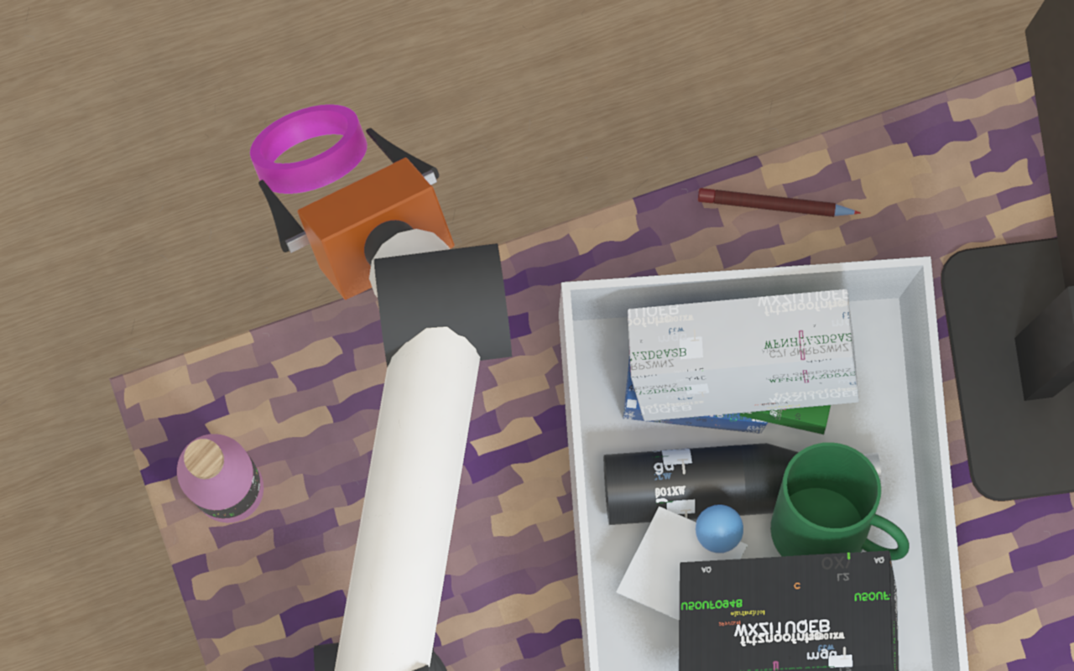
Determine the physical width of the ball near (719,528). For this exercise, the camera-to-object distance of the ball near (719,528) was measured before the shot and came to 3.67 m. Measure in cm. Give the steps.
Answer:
Depth = 367.0 cm (from the question)
Opposite edges: (696, 529), (742, 529)
Size in the image = 742 - 696 = 46 px
Focal length: about 3240 px
Actual size = depth * size in the image / focal length = 367.0 * 46 / 3240 = 5.2 cm
